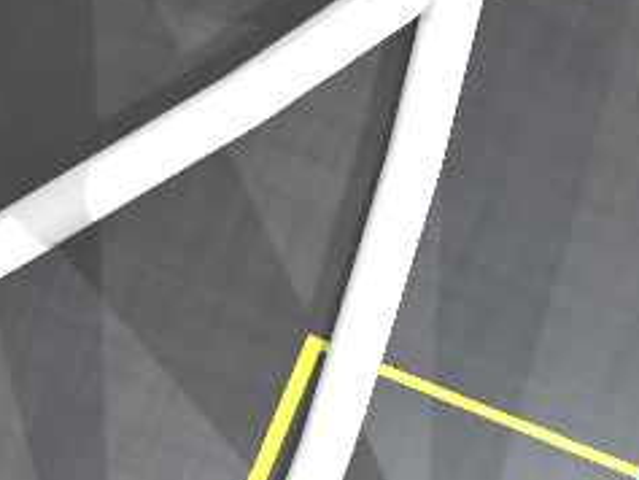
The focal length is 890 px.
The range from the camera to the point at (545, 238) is 11.6 cm.
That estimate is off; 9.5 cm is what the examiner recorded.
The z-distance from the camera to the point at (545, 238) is 9.5 cm.
